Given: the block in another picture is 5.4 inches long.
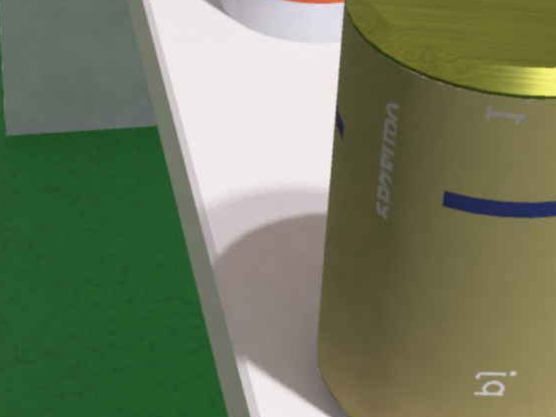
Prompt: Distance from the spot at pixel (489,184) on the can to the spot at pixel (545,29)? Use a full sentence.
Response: Taking depth into account, the spot at pixel (489,184) on the can and the spot at pixel (545,29) are 1.4 inches apart.

